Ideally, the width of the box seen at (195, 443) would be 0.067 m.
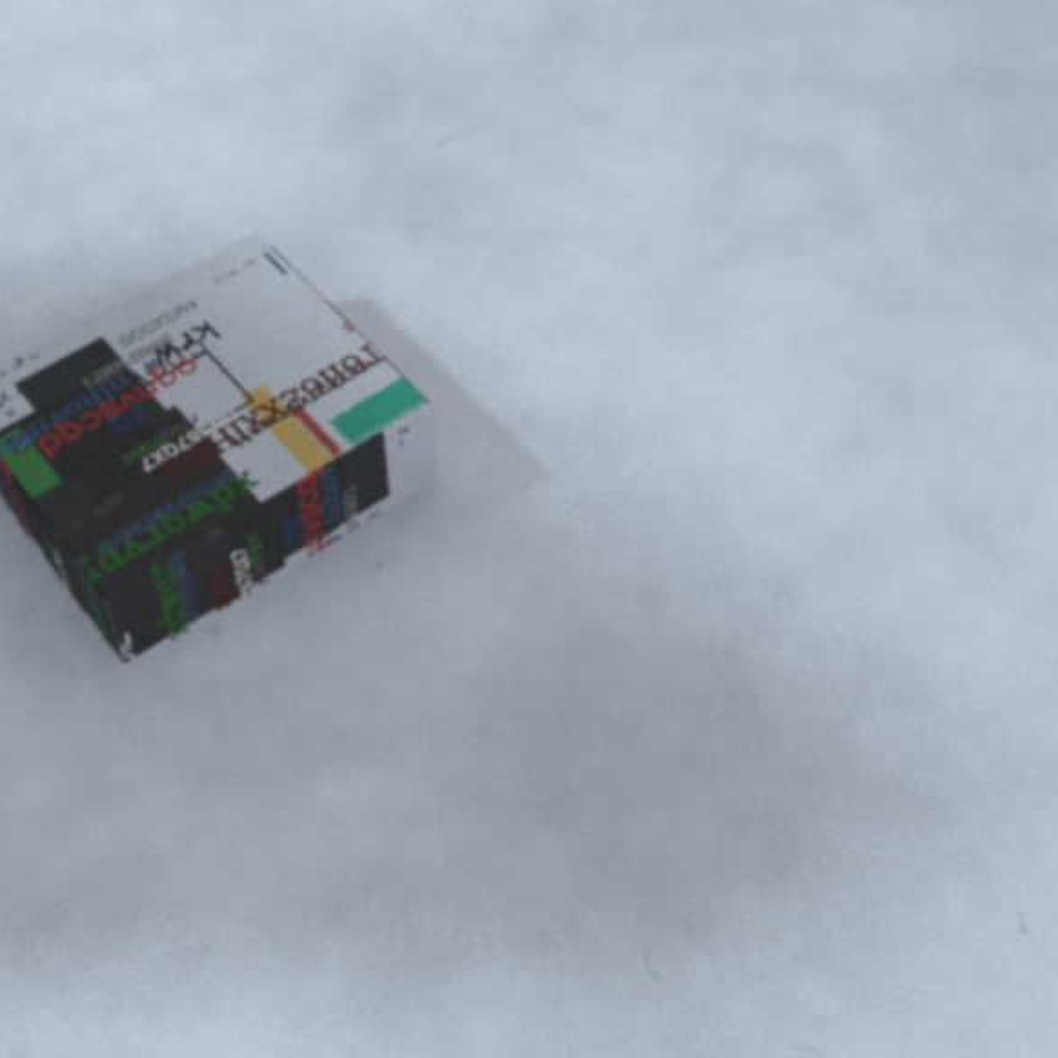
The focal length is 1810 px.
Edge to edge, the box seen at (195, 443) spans 0.088 m.
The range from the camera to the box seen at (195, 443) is 0.398 m.
